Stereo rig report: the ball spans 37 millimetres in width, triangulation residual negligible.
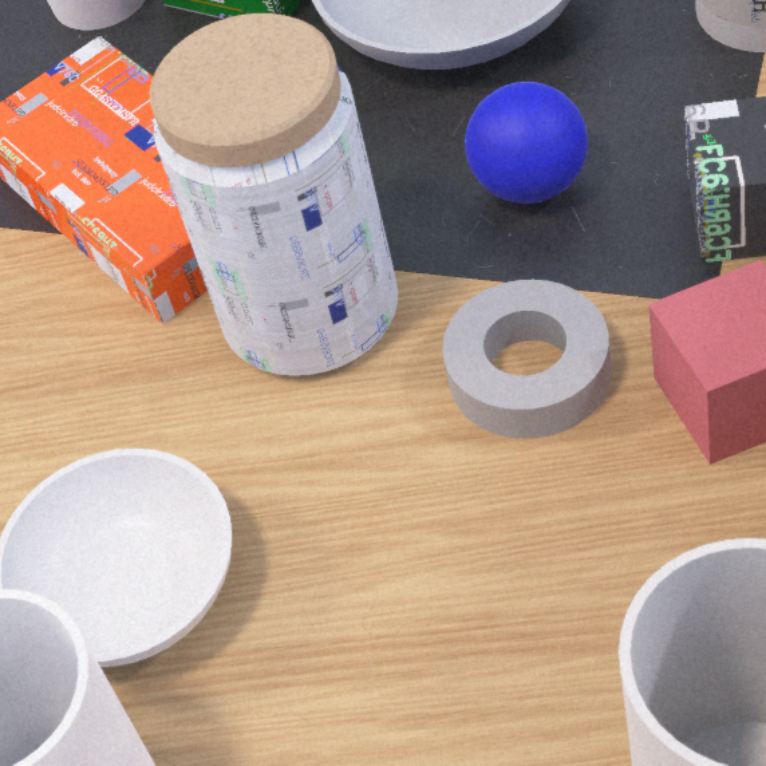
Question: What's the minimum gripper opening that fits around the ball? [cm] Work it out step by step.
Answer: True size = 3.7 cm, as given
No estimate is needed, so the answer is 3.7 cm.
